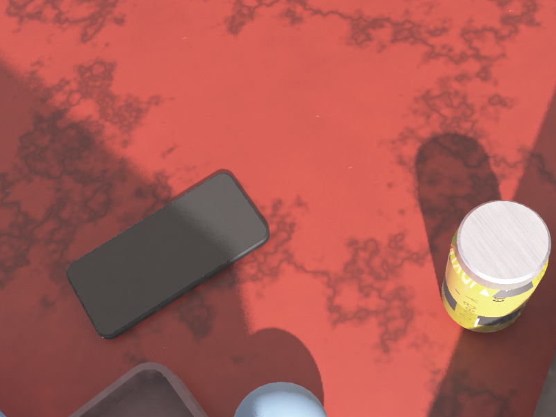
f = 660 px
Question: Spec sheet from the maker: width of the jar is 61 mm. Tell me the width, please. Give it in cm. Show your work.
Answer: Physical size ≈ 6.1 cm, as given
Answer: 6.1 cm
